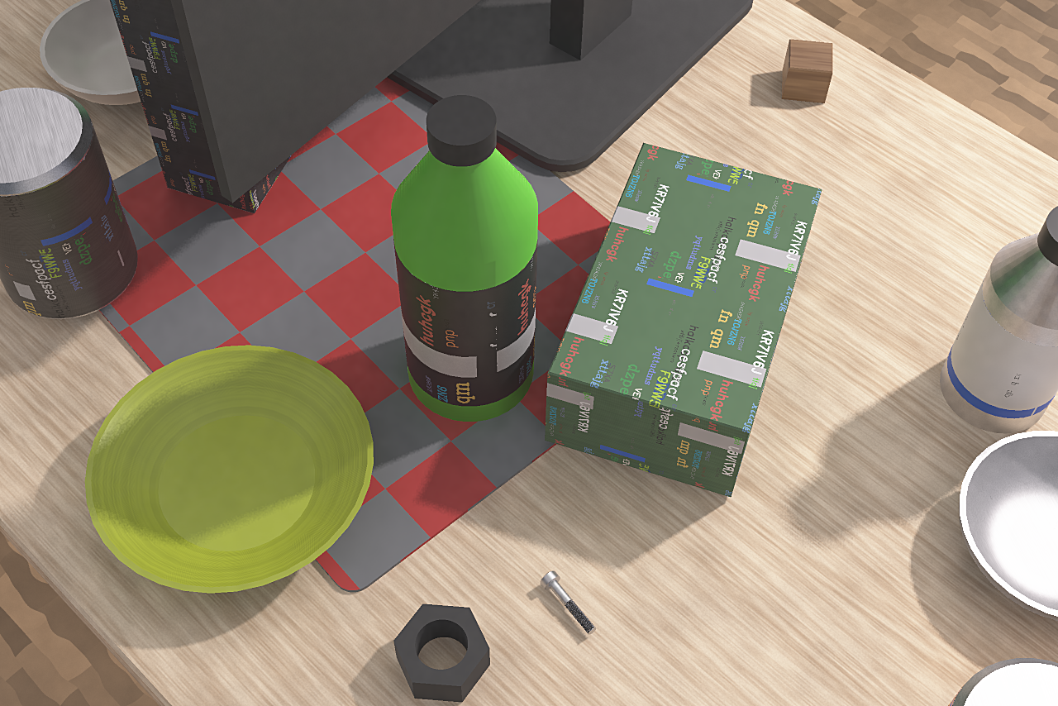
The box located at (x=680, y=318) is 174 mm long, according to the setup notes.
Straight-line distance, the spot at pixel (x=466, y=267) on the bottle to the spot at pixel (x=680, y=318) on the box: 126 mm.
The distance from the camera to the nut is 631 mm.
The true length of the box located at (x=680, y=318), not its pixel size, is 174 mm.
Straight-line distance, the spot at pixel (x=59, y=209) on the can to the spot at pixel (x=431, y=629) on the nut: 281 mm.
